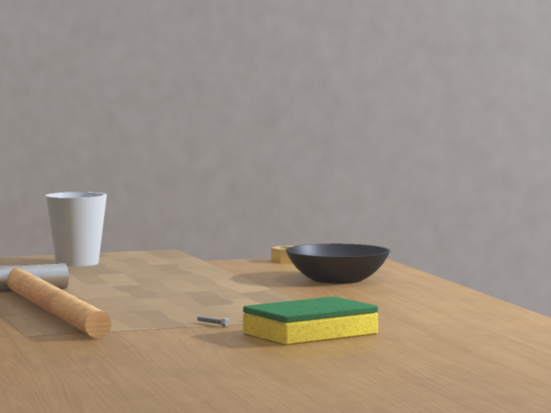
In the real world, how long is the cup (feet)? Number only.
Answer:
0.3
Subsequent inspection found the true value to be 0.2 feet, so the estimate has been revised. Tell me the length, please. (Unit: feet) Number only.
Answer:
0.2
